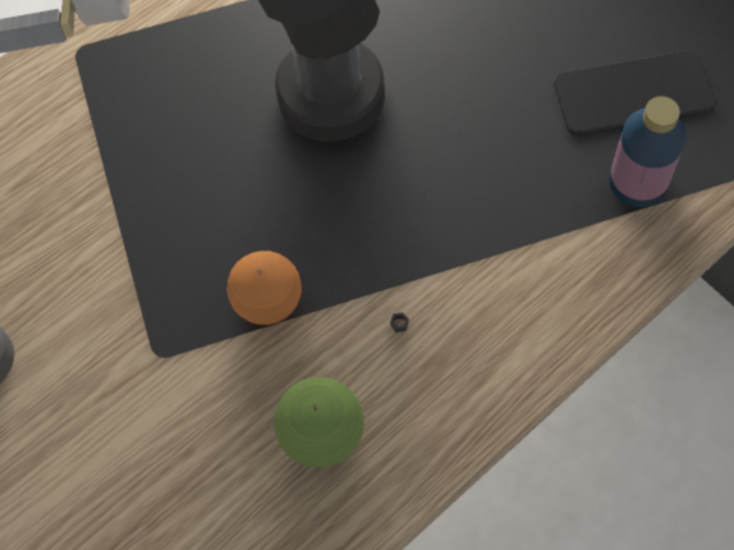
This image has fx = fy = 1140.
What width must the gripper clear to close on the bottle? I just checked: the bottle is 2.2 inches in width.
2.2 inches
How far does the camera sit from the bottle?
41.7 inches
